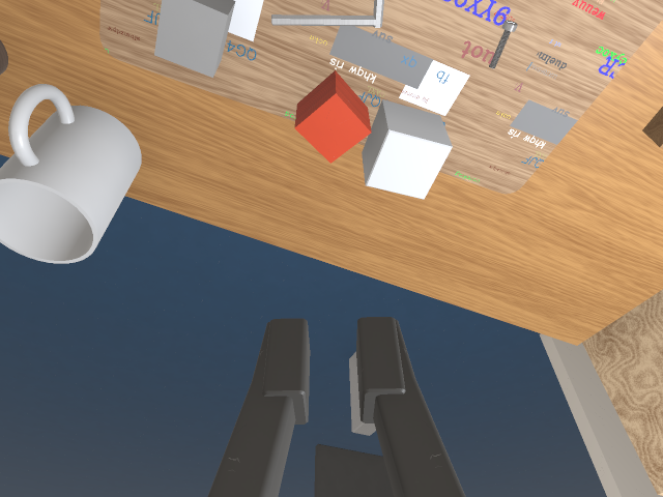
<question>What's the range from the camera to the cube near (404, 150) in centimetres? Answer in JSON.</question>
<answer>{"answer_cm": 32}</answer>
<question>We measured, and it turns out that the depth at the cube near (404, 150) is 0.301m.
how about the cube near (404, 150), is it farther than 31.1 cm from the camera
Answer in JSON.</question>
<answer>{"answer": false}</answer>
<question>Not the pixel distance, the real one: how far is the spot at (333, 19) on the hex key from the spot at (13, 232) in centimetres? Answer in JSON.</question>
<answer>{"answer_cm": 25.8}</answer>
